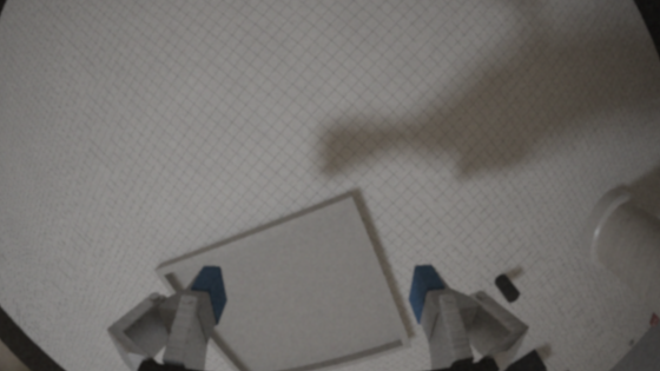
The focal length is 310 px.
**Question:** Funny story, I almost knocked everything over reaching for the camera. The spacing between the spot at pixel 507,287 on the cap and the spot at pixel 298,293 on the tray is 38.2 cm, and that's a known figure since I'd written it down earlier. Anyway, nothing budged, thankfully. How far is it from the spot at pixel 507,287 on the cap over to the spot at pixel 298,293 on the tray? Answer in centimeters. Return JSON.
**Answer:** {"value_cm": 38.2}

